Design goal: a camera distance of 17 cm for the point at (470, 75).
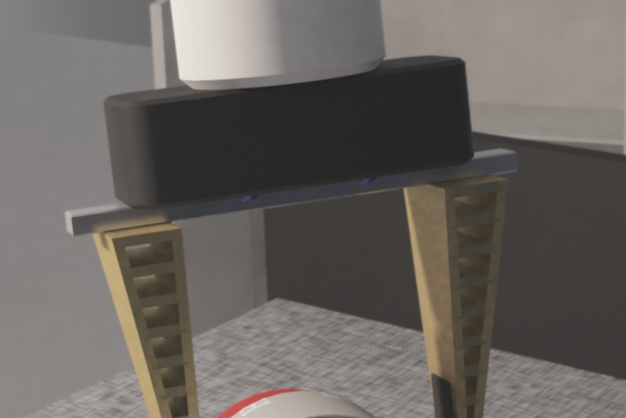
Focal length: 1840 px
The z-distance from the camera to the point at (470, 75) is 271.1 cm.
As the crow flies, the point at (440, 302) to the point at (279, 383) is 96.5 cm.
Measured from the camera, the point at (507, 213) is 149.8 cm away.
